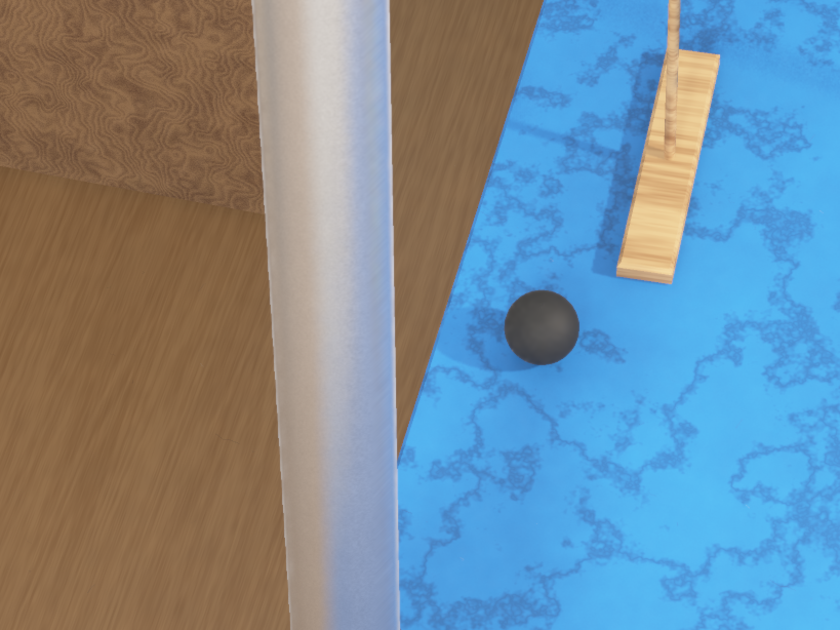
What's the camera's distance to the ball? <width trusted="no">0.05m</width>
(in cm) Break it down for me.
True size ~ 3.9 cm
Edges: (505, 327), (578, 327)
Size in the image = 578 - 505 = 73 px
Focal length ~ 3900 px
Distance = focal length * true size / size in the image = 3900 * 3.9 / 73 = 208.4 cm
